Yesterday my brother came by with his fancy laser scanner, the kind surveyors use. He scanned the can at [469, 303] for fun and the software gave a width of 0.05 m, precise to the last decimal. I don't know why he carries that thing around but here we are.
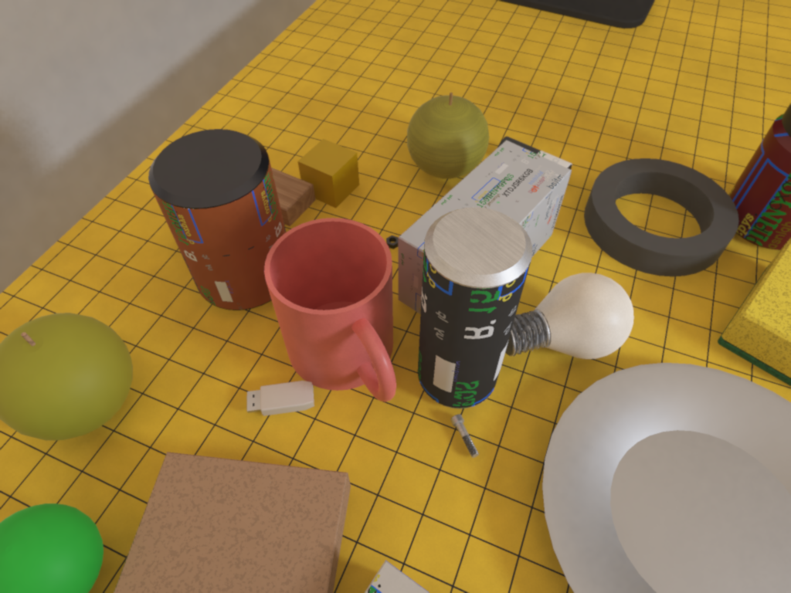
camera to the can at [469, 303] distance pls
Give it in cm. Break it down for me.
Physical span ≈ 5.0 cm, as given
Opposite edges: (421, 304), (516, 311)
Span in pixels = √((516 − 421)² + (311 − 304)²) = 95 px
Focal length ≈ 560 px
Distance = focal length × physical span ÷ span in pixels = 560 × 5.0 ÷ 95 = 29.5 cm
